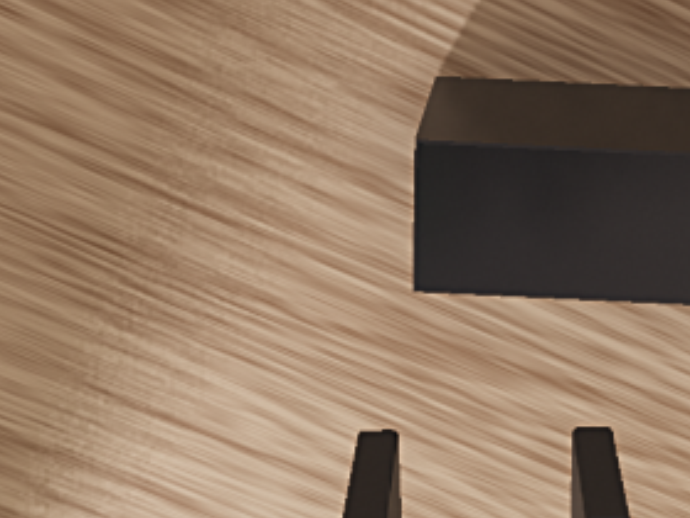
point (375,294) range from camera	26.6 cm.
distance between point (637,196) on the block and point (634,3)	5.6 cm.
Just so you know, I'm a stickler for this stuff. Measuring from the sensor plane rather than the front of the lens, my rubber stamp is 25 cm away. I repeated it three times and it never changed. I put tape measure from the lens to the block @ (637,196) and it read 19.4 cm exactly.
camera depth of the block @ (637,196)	19.4 cm.
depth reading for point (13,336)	28.8 cm.
